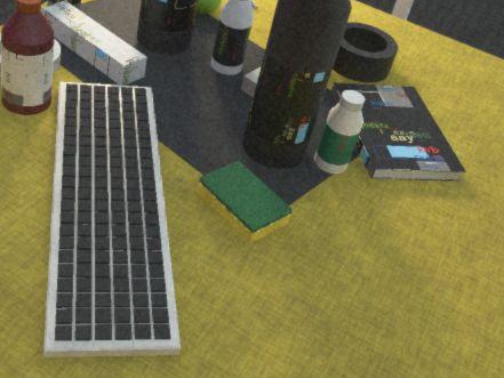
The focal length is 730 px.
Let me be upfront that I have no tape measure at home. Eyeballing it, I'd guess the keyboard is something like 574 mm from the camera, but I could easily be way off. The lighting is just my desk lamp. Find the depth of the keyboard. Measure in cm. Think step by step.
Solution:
Real span: about 12.8 cm
Opposite edges: (52, 219), (166, 219)
Span in pixels = 166 - 52 = 114 px
Distance = focal length * real span / span in pixels = 730 * 12.8 / 114 = 82.0 cm
